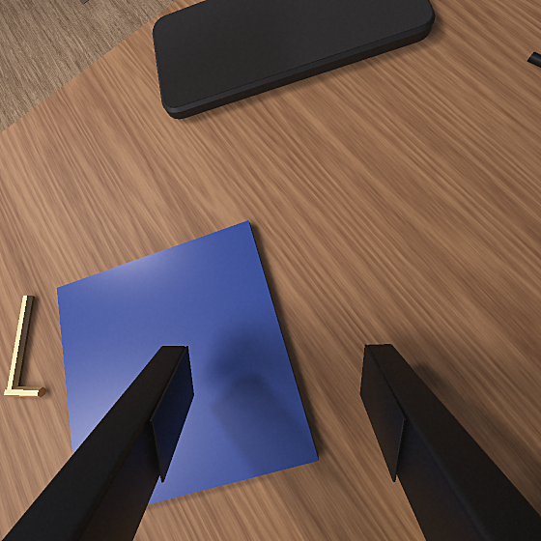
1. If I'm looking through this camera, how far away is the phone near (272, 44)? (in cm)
The depth is 16 cm.
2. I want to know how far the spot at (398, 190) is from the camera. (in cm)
Around 14 cm.
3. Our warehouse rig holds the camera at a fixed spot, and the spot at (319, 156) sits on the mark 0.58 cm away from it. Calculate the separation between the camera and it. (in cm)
I think there's been a mix-up: it looks like 15 cm, not 0.58 cm.
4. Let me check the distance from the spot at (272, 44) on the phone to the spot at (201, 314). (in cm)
My estimate is 15 cm.
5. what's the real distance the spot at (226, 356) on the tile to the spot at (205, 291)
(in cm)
They're about 3 cm apart.
